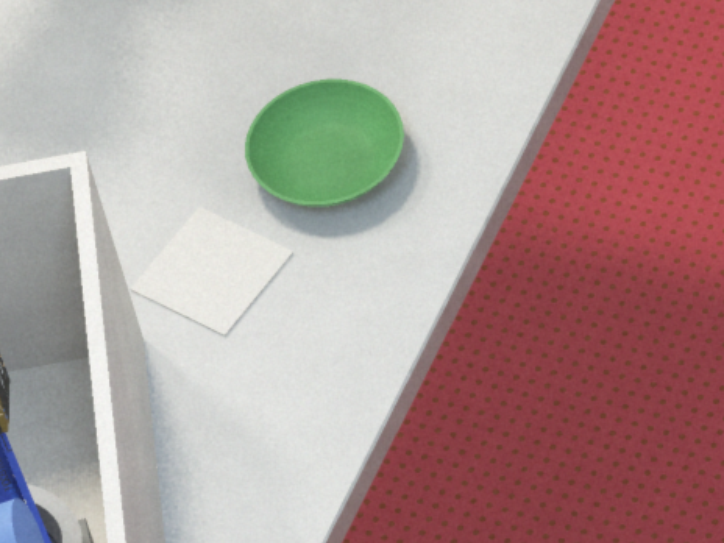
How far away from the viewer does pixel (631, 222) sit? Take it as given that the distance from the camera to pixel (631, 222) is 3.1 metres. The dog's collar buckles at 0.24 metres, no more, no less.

3.1 metres

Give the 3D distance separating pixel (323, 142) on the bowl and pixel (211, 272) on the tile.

0.1 metres

